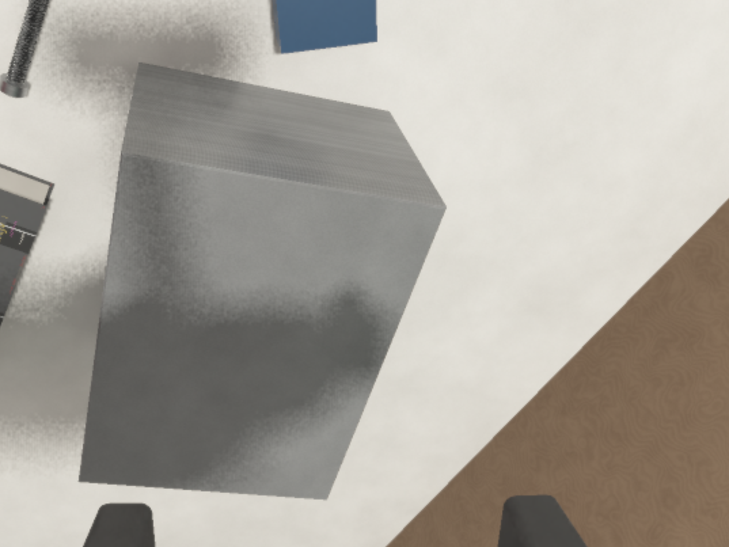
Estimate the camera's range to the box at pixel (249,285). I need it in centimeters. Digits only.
27.1
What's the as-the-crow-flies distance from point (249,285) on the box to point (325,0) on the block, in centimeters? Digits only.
11.9
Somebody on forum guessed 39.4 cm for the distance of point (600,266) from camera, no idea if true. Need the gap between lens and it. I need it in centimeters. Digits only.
42.8
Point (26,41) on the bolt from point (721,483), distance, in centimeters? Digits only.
51.4
